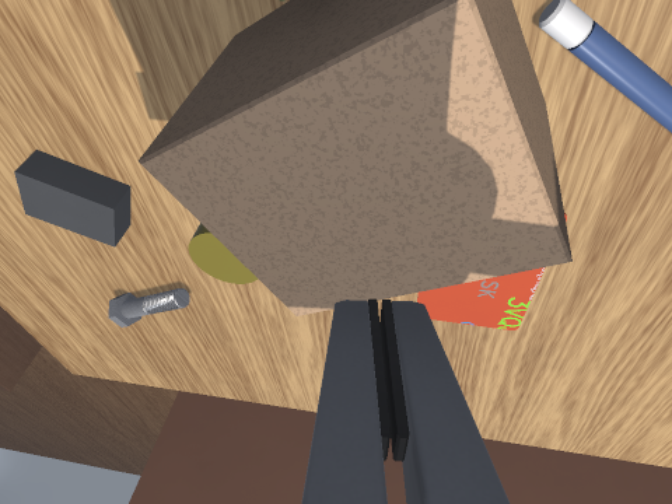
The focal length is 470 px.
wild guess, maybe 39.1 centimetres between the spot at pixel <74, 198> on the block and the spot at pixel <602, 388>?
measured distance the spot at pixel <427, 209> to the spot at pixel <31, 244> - 26.8 centimetres
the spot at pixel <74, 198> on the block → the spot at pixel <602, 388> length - 30 centimetres
